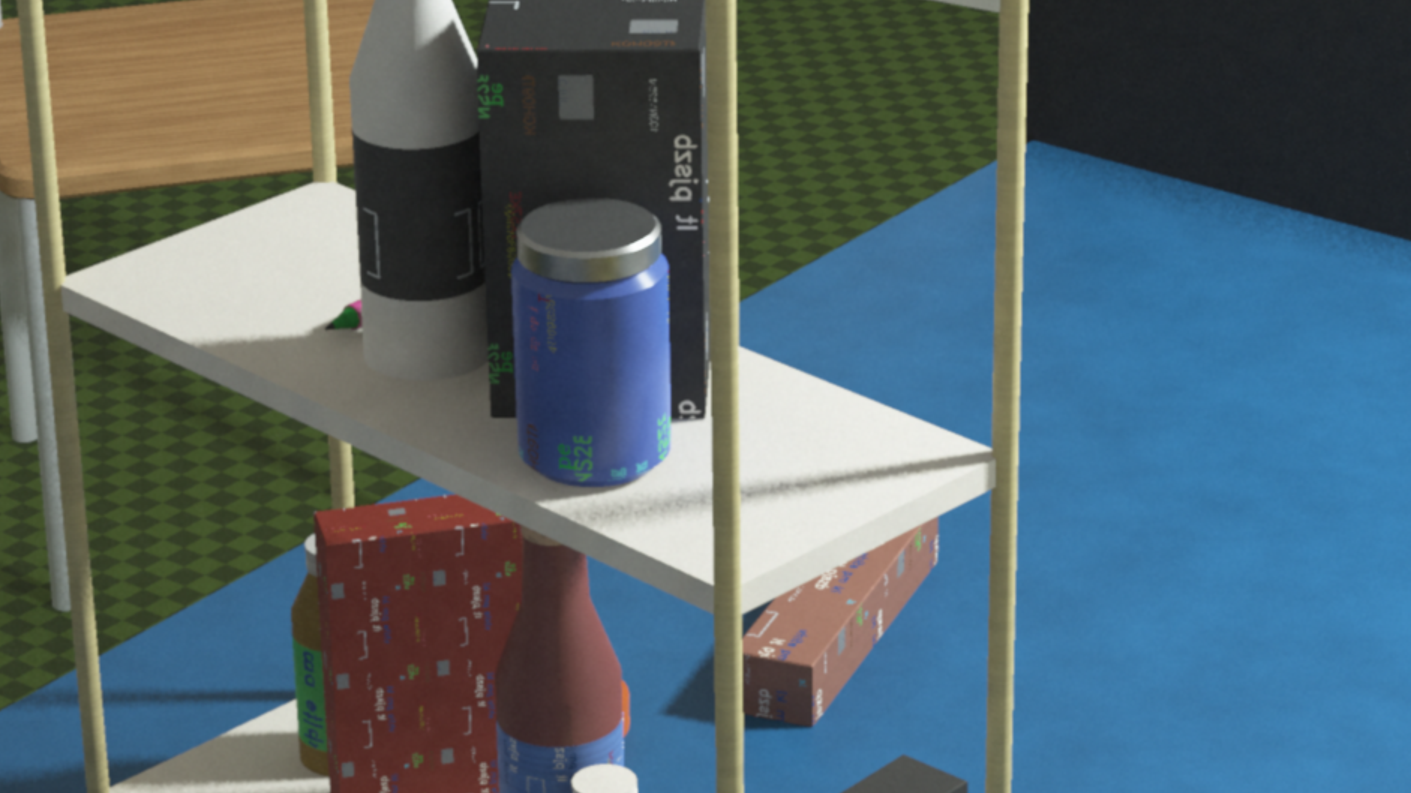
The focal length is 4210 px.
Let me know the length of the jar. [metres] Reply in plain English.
Probably 0.12 m.
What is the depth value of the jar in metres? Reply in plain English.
I'd say 1.8 m.
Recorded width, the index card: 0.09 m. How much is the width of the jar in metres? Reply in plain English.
Maybe 0.07 m.
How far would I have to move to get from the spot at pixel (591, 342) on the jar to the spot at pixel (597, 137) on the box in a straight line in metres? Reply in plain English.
About 0.1 m apart.
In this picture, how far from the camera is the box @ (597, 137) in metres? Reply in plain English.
About 1.83 m.
